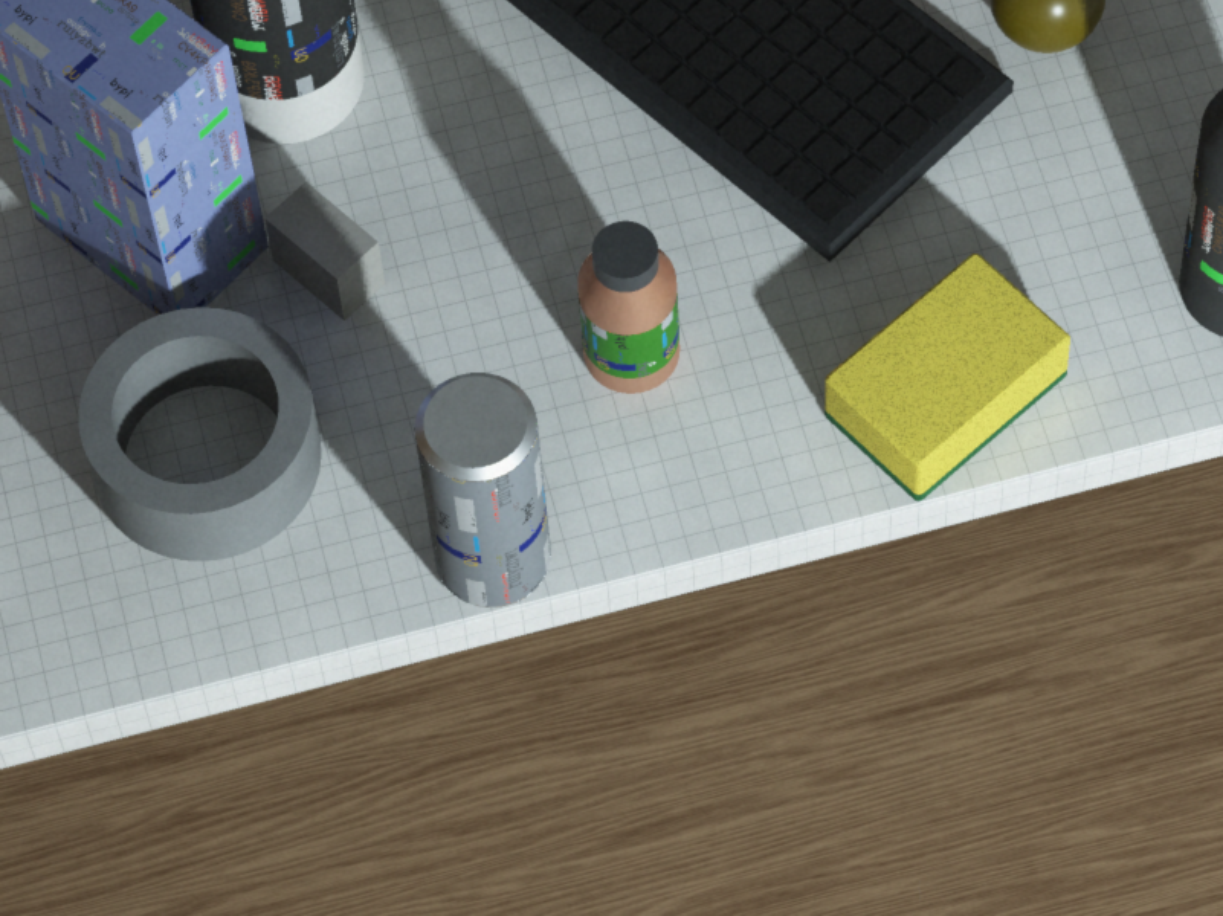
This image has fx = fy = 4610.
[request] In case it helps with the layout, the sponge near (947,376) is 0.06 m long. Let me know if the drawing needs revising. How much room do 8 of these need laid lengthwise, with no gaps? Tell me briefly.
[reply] It works out to 0.48 m.
